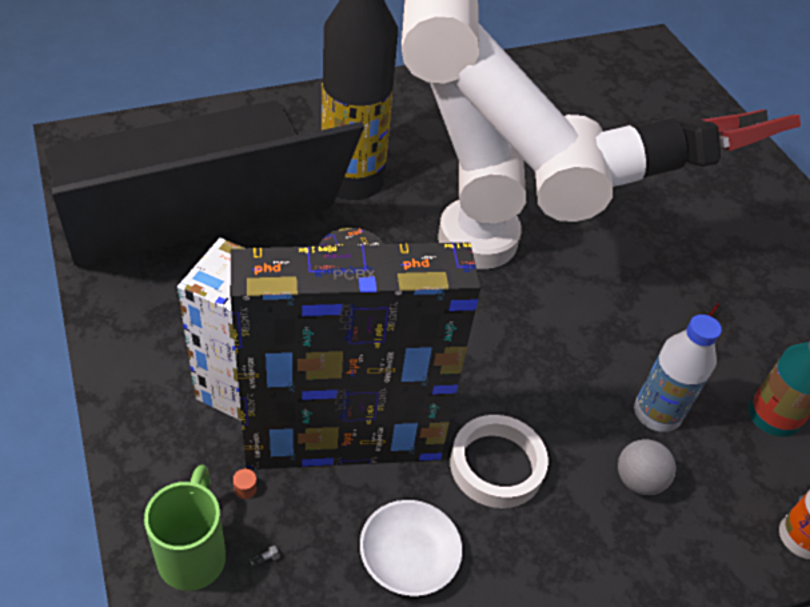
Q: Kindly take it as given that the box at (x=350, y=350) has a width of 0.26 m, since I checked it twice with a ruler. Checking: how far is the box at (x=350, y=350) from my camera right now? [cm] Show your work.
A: Real span ≈ 26.0 cm (as stated)
Opposite edges: (237, 359), (465, 352)
Span in pixels = sqrt((465 - 237)^2 + (359 - 352)^2) = 228 px
Focal length ≈ 900 px
Distance = focal length * real span / span in pixels = 900 * 26.0 / 228 = 102.6 cm
